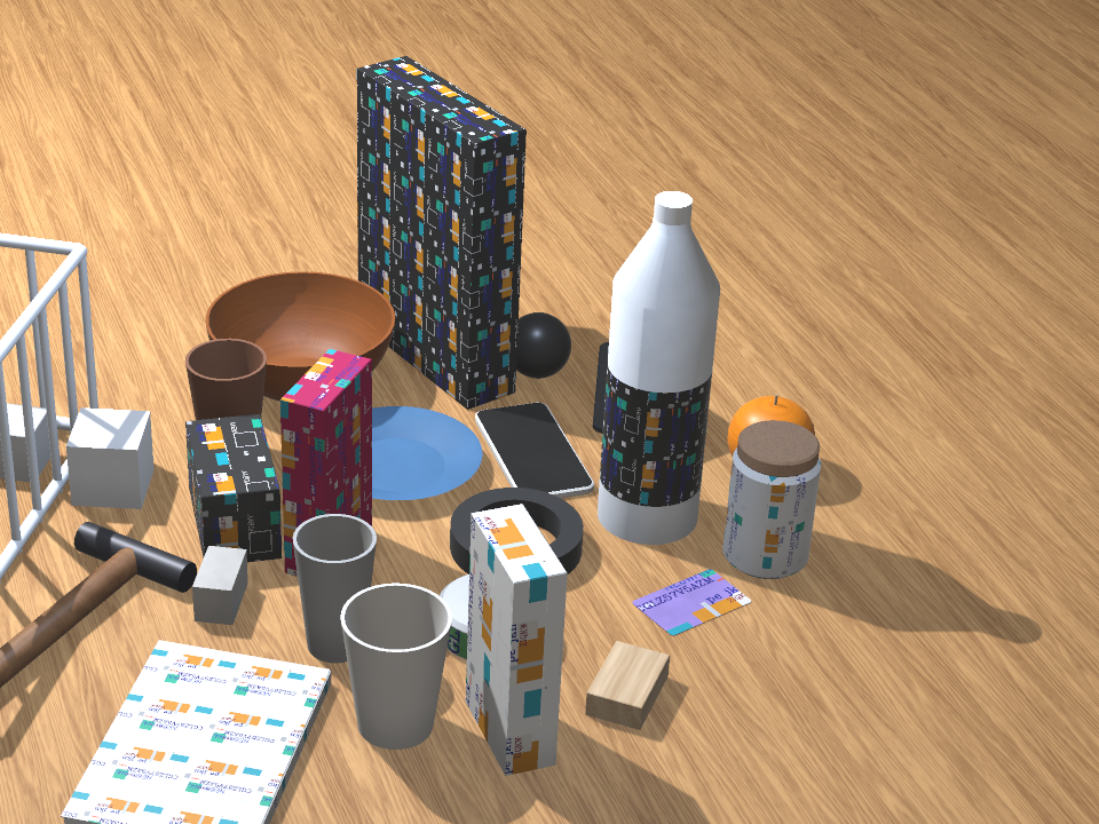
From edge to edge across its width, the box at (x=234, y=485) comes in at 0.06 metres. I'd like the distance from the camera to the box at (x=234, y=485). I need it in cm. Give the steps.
Real size = 6.0 cm, as given
Edges: (191, 494), (278, 485)
Size in the image = √((278 - 191)² + (494 - 485)²) = 87 px
Focal length ≈ 2170 px
Distance from the camera = focal length × real size / size in the image = 2170 × 6.0 / 87 = 149.7 cm
